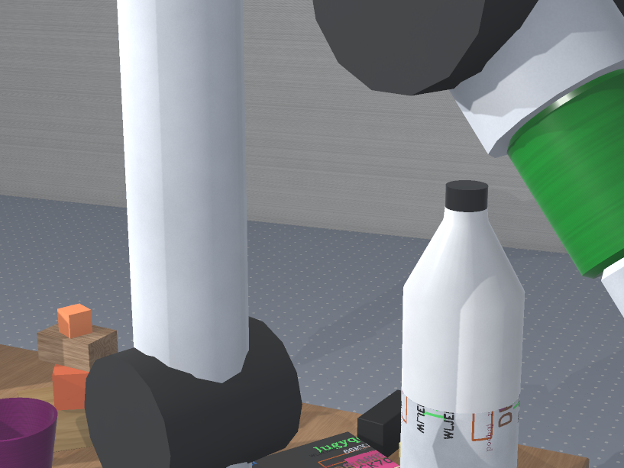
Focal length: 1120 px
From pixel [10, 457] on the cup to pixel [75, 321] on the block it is 0.166 metres.
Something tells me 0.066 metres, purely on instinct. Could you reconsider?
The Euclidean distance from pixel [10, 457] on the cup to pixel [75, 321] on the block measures 0.166 metres.
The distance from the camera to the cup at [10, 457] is 0.935 metres.
